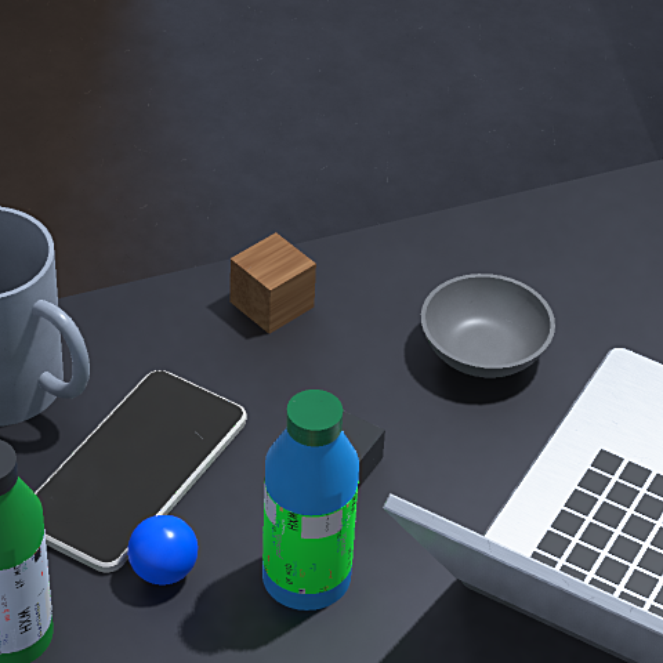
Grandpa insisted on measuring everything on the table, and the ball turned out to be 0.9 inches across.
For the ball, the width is 0.9 inches.
